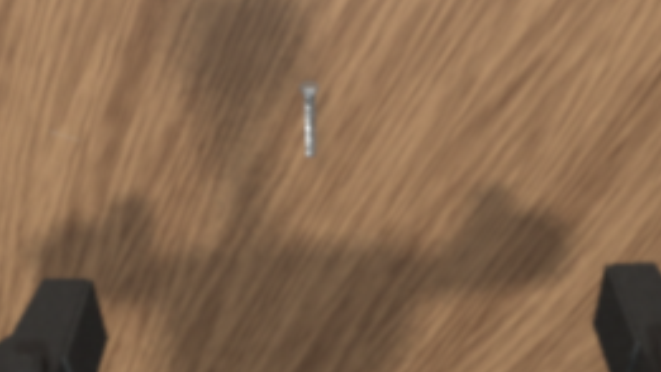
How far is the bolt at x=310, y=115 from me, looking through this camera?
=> 24.1 centimeters
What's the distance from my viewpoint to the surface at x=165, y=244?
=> 27.8 centimeters
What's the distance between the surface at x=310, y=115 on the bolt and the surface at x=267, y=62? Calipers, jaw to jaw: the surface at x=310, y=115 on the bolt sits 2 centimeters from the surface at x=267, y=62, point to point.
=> 2 centimeters
